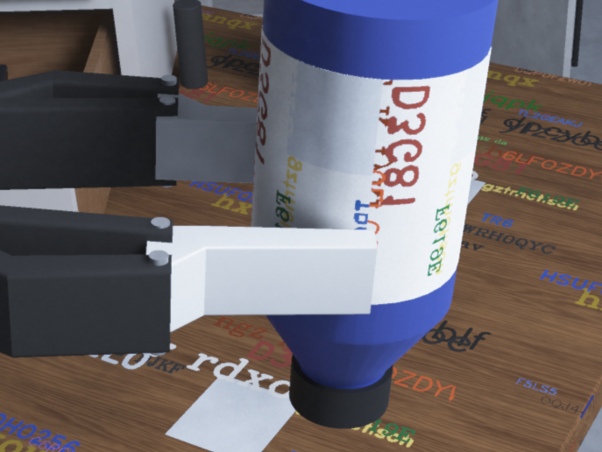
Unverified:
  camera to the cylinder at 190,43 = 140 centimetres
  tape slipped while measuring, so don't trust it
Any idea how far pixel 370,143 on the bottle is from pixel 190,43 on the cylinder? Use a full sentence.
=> Going straight from pixel 370,143 on the bottle to pixel 190,43 on the cylinder covers 89.3 centimetres.
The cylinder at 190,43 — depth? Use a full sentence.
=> Seen from the camera, the cylinder at 190,43 lies at a depth of 118.6 centimetres.
